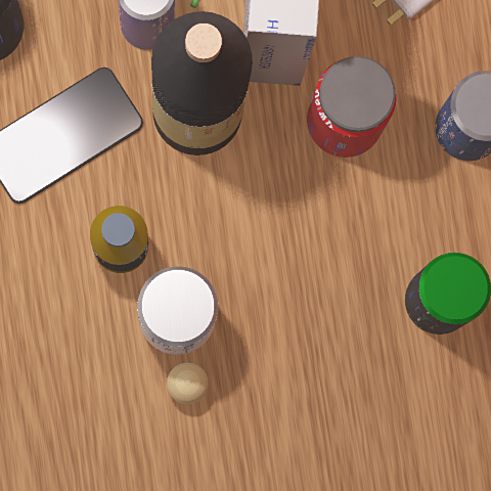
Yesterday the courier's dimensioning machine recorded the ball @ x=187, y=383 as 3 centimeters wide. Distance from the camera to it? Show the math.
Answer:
Physical size ≈ 3.0 cm (from the question)
Opposite edges: (167, 383), (208, 383)
Size in pixels = 208 - 167 = 41 px
Focal length ≈ 2100 px
Distance from the camera = focal length · physical size / size in pixels = 2100 · 3.0 / 41 = 153.7 cm
